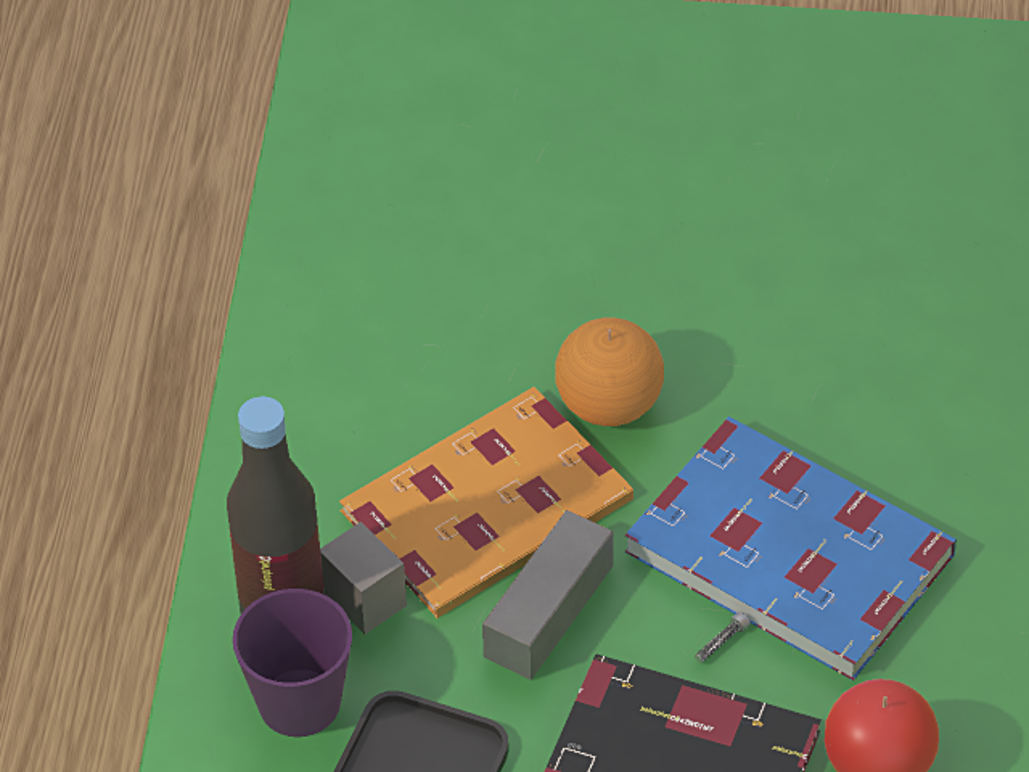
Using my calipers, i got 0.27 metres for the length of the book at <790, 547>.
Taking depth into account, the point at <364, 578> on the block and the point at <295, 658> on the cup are 0.1 metres apart.
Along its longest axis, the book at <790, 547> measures 0.27 metres.
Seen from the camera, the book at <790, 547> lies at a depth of 3.81 metres.
